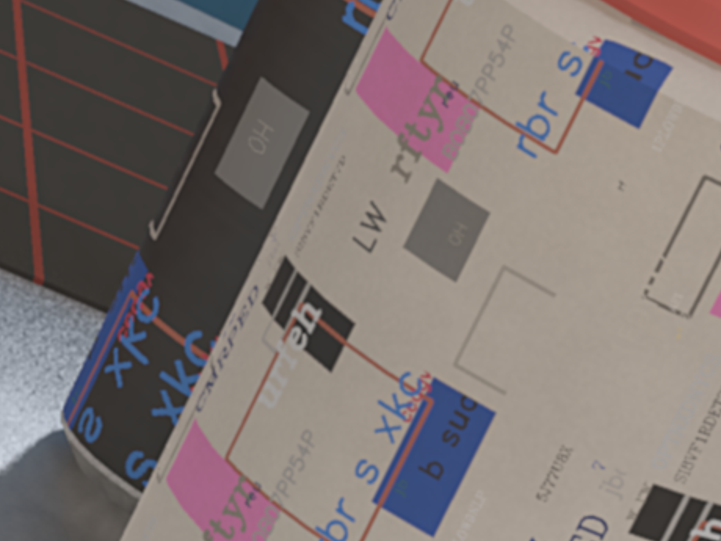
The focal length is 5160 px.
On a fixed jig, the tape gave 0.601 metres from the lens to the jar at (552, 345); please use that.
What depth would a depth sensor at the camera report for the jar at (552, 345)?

0.601 metres.

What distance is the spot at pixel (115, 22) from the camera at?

1.034 metres.

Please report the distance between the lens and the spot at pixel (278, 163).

0.736 metres.

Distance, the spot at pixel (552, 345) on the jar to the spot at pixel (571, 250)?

0.012 metres.

